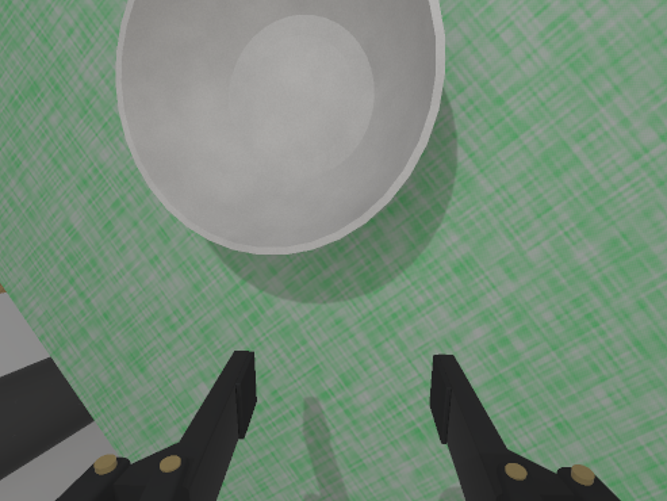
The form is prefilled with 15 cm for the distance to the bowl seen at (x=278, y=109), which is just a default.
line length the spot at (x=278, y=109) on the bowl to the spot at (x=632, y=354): 18.6 cm
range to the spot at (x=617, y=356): 17 cm
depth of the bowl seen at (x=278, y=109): 19.5 cm
